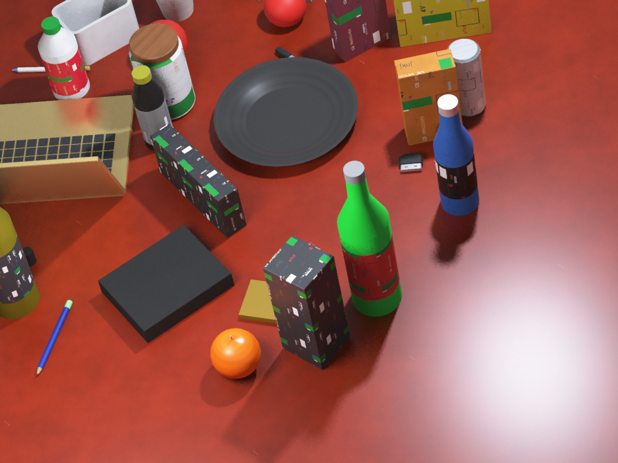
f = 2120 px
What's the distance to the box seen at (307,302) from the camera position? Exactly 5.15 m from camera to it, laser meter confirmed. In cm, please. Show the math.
Depth ≈ 515.0 cm (given)
There's nothing to calculate: the depth is 515.0 cm.
